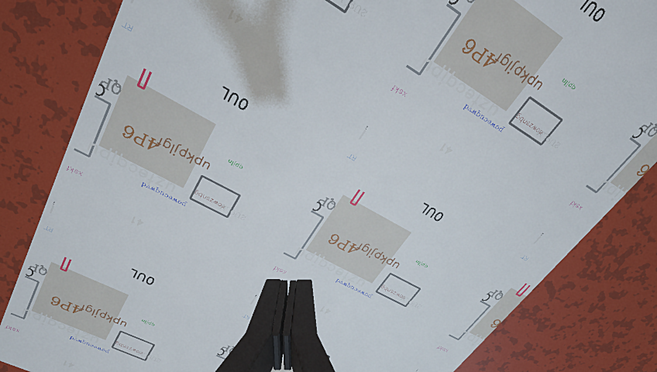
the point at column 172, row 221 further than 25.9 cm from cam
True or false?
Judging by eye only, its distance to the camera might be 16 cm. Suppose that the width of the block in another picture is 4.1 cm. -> False.
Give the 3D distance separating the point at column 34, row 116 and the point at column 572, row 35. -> 20.5 cm.
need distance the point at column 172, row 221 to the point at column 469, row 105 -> 13.2 cm.
